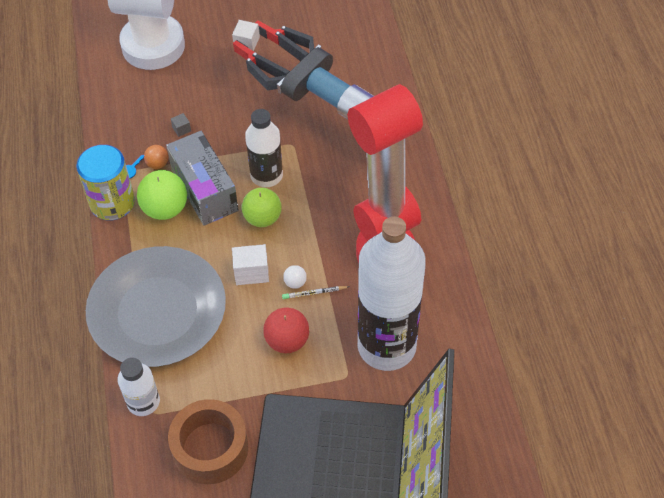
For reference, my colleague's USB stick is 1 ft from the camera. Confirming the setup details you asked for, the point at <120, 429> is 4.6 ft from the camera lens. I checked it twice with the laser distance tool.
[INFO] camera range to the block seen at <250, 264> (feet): 4.9
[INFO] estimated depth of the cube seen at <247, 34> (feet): 5.3
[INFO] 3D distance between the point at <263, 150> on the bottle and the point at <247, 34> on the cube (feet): 0.6
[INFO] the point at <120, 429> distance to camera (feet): 4.6
